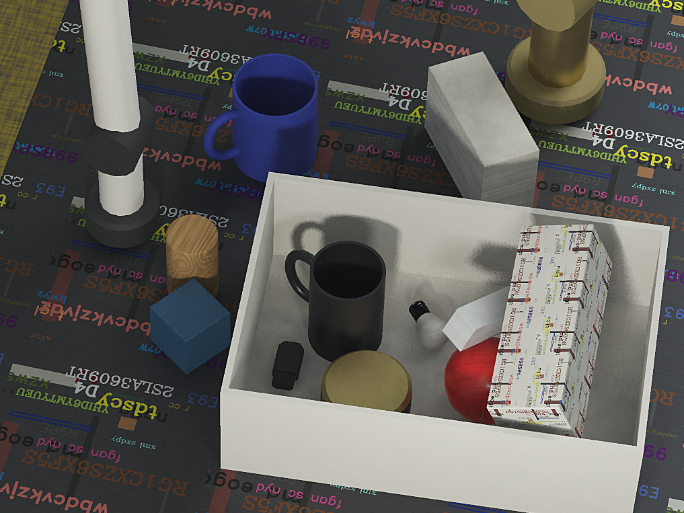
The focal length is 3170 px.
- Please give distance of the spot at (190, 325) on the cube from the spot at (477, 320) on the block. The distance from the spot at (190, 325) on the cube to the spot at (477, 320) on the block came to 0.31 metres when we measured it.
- 0.31 metres
